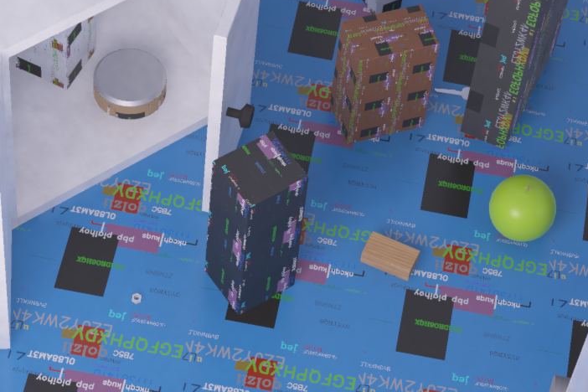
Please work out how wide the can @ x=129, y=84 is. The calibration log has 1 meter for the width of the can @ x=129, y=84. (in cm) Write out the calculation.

1 meter can't be right, so I'll go by the picture.
Distance from the camera ≈ 251.6 cm
Opposite edges: (93, 84), (166, 84)
Span in pixels = 166 − 93 = 73 px
Focal length ≈ 2160 px
Real span = distance from the camera × span in pixels ÷ focal length = 251.6 × 73 ÷ 2160 = 8.5 cm
